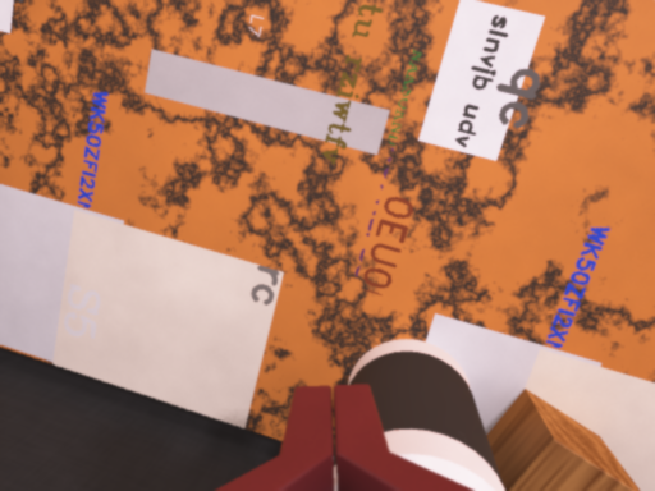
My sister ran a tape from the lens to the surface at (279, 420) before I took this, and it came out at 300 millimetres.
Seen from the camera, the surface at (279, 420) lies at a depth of 300 millimetres.
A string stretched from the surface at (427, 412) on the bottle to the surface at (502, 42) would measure 192 millimetres.
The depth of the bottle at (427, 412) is 196 millimetres.
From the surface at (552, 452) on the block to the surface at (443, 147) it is 166 millimetres.
